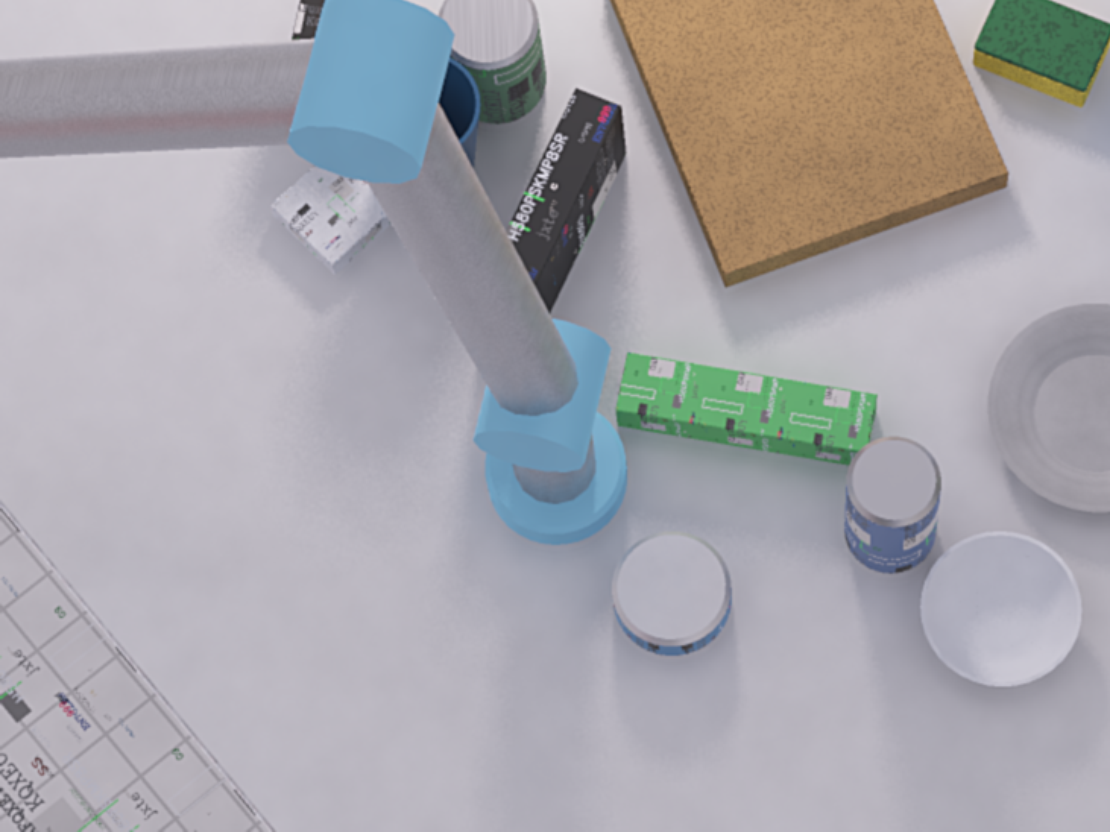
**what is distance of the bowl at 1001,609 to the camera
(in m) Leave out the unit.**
2.88

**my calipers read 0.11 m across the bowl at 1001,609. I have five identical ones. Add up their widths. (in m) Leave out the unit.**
0.55

